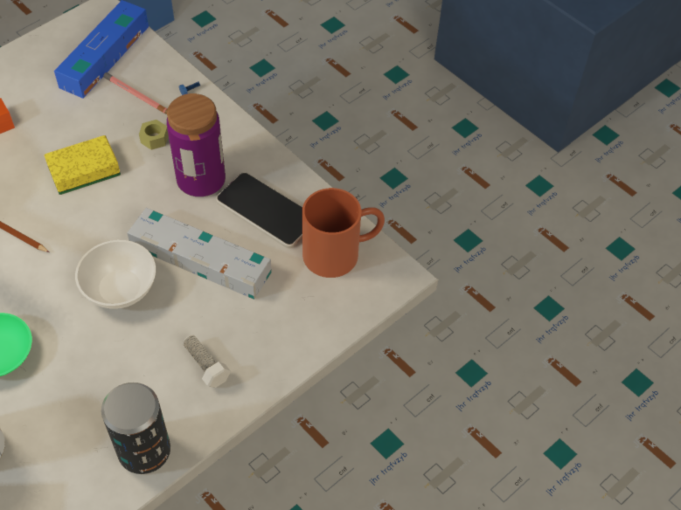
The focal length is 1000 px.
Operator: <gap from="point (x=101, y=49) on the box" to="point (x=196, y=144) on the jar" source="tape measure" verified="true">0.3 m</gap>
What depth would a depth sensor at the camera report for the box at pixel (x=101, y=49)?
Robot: ~1.4 m
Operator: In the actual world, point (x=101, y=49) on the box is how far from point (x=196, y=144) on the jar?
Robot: 0.3 m
